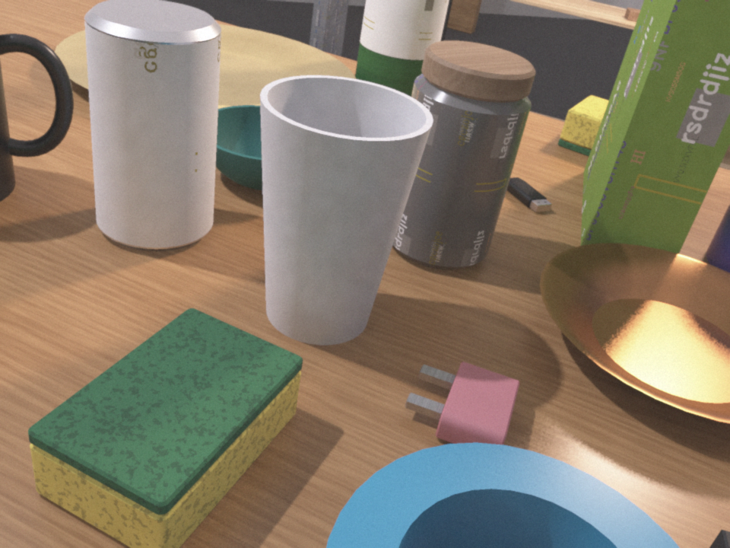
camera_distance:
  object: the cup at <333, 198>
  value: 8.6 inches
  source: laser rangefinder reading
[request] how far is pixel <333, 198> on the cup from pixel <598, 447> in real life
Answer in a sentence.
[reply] A straight line from pixel <333, 198> on the cup to pixel <598, 447> would be 4.8 inches long.
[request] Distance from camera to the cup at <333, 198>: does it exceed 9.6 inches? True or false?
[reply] false
